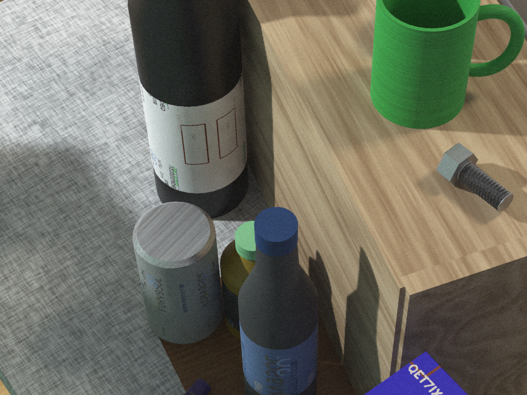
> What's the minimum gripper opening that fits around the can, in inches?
About 2.5 in.
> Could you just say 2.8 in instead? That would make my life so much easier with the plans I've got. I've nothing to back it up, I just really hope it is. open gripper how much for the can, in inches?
About 2.5 in.
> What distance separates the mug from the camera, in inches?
About 31.5 in.
